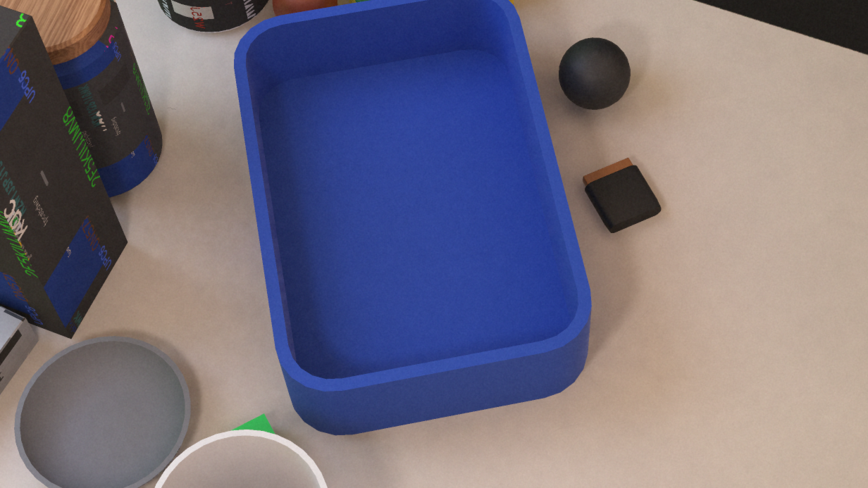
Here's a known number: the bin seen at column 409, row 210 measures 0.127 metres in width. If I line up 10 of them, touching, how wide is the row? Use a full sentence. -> That comes to 1.27 metres.
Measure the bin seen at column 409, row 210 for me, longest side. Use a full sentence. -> Along its longest axis, the bin seen at column 409, row 210 measures 0.19 metres.
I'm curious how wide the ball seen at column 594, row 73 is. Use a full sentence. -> For the ball seen at column 594, row 73, the width is 0.031 metres.
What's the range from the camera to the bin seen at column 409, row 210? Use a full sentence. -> The depth of the bin seen at column 409, row 210 is 0.728 metres.
